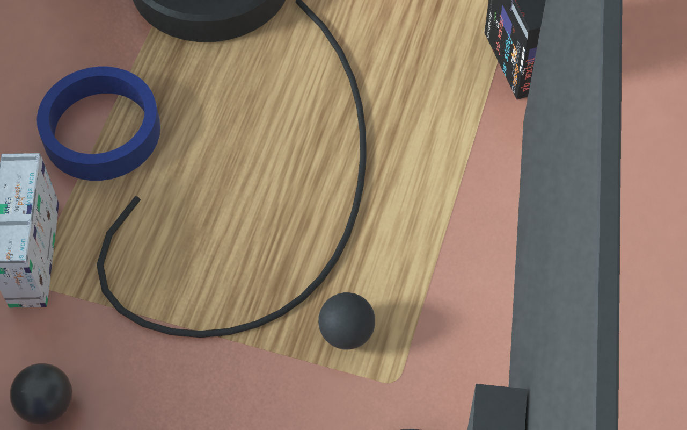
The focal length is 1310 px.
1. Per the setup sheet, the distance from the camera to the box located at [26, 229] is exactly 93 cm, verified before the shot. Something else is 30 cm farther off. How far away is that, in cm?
It works out to 123 cm.
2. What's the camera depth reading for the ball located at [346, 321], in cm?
93 cm.
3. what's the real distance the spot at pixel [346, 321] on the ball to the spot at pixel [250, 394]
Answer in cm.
9 cm
